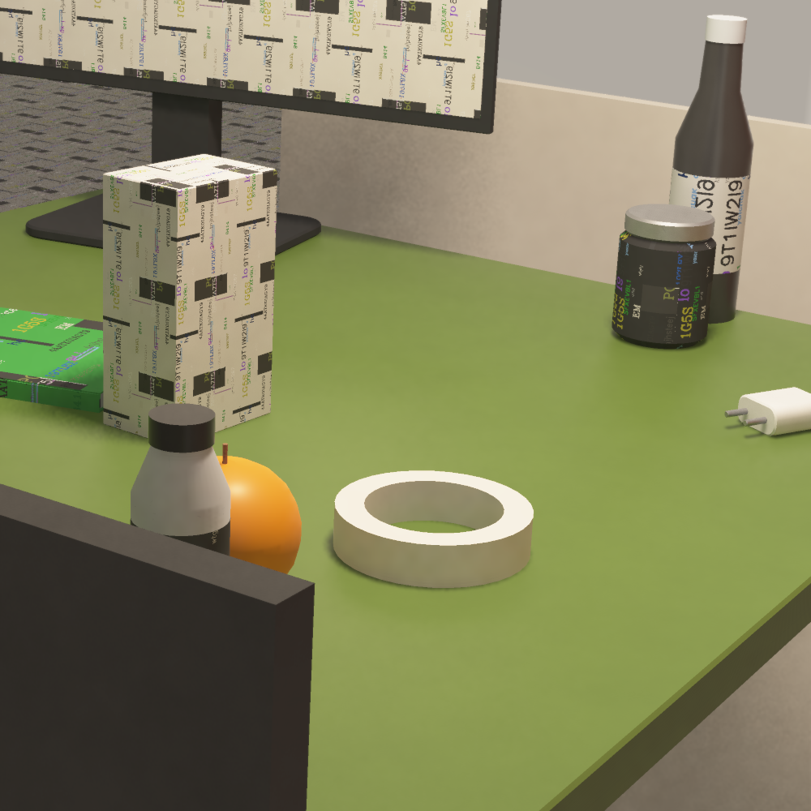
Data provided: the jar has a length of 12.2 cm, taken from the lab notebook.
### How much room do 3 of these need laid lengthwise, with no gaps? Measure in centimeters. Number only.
36.6

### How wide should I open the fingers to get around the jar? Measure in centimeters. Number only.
7.9

